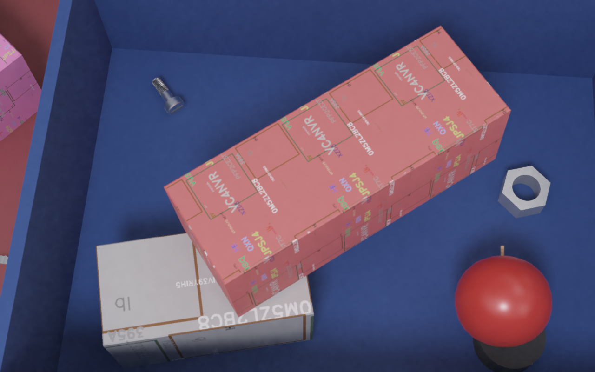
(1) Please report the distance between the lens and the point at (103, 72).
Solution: about 72.5cm
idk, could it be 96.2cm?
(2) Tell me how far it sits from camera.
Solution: about 72.5cm
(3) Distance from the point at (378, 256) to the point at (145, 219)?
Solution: about 17.5cm
